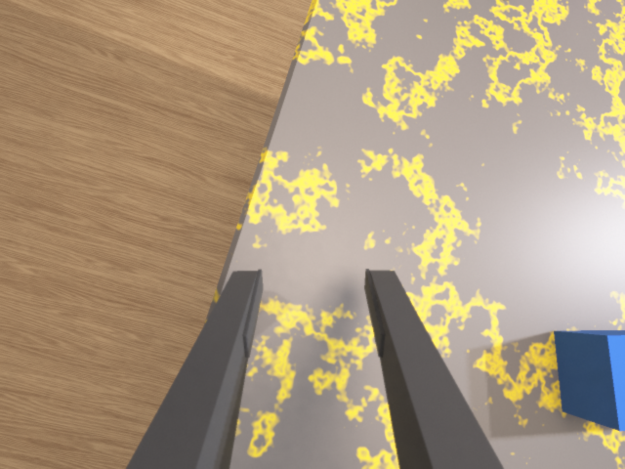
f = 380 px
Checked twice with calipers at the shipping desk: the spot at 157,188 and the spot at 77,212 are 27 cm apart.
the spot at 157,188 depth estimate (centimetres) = 136
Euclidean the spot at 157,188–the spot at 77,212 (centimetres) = 27
